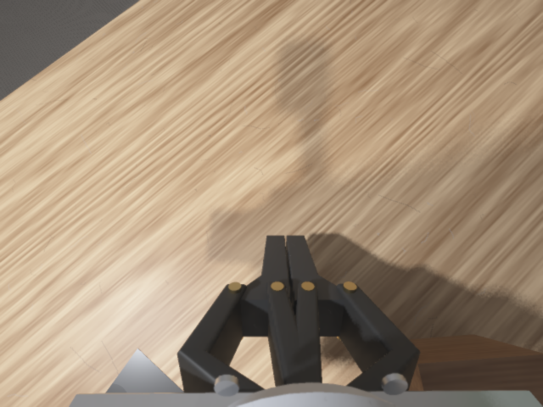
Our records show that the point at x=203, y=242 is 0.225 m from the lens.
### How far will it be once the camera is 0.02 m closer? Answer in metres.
That would be 0.205 m.

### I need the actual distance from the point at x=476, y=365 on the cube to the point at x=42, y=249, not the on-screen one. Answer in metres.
I get 0.317 m.

